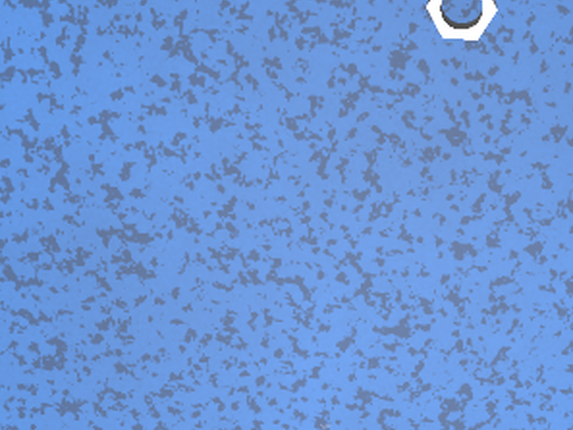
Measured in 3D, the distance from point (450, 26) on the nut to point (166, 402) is 0.089 m.
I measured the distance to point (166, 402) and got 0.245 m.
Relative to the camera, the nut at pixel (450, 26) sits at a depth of 0.208 m.
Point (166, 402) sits 0.245 m from the camera.
